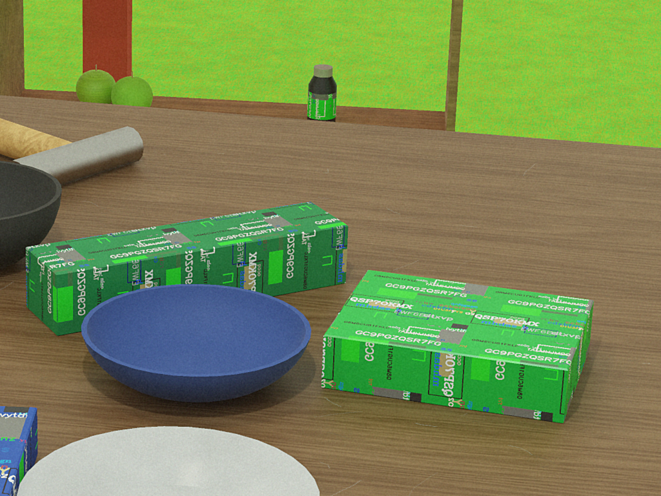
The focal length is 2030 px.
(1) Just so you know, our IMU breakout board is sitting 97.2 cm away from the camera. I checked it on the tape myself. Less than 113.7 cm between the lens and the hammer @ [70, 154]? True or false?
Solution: False.
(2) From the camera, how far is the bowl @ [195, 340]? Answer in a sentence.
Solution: The range from the camera to the bowl @ [195, 340] is 116.9 cm.
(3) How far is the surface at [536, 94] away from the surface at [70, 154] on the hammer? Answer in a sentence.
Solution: As the crow flies, the surface at [70, 154] on the hammer to the surface at [536, 94] is 300.9 cm.
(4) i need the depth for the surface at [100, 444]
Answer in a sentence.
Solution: Relative to the camera, the surface at [100, 444] sits at a depth of 101.6 cm.
